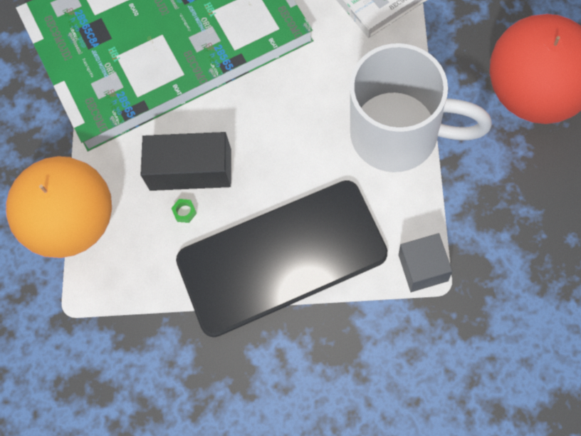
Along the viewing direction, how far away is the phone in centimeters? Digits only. 66.9
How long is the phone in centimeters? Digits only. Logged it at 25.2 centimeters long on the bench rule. 25.2
